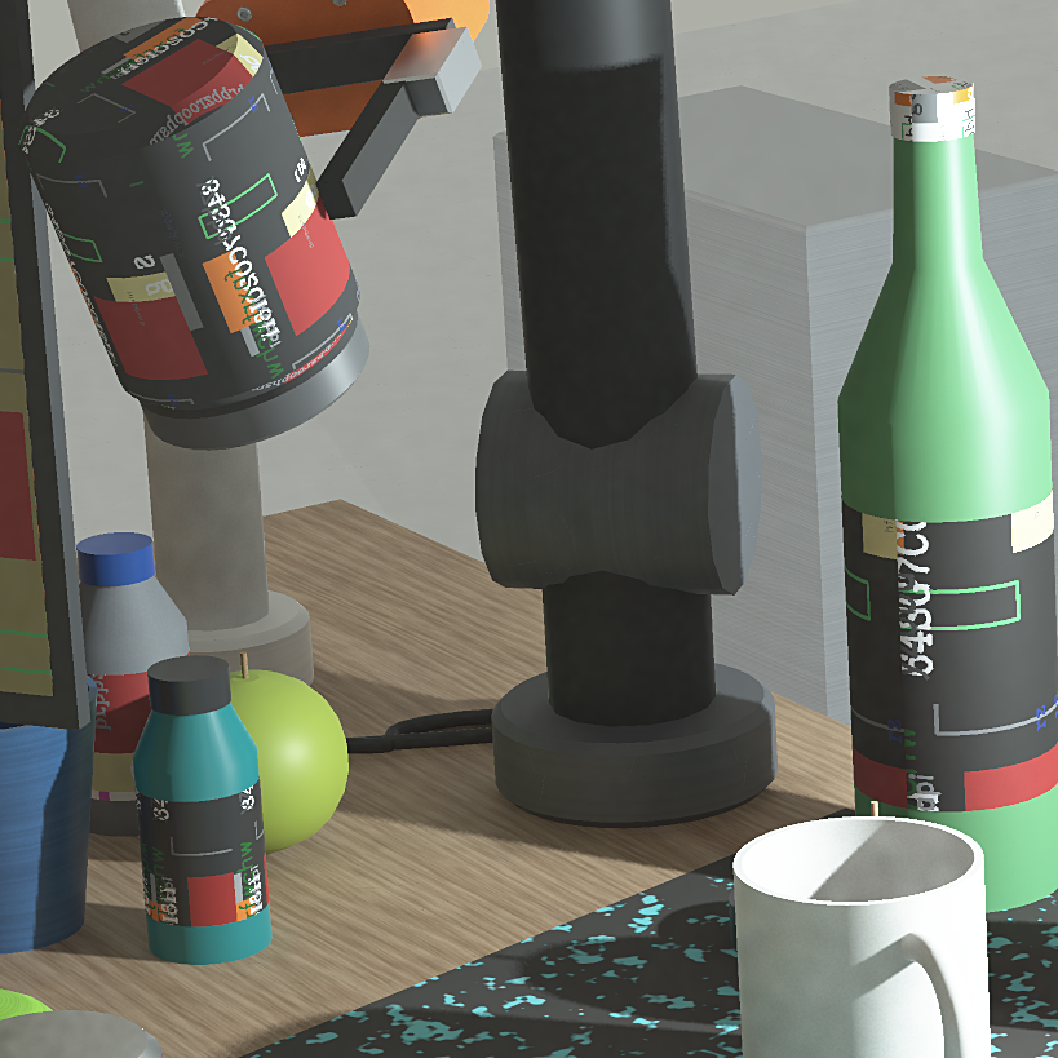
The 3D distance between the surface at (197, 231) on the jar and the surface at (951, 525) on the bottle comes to 0.43m.
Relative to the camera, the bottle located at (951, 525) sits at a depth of 1.86m.
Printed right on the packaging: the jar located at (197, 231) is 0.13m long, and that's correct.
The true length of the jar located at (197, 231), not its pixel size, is 0.13m.
